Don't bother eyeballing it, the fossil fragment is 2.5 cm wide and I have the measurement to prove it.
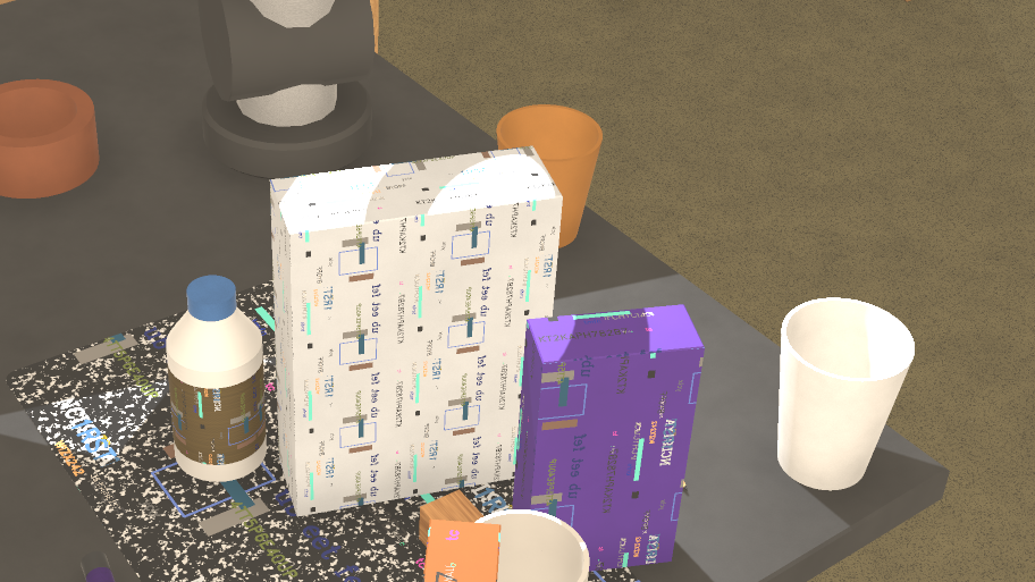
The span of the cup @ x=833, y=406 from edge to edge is 7.2 cm.
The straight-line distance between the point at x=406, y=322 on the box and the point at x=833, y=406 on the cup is 27.6 cm.
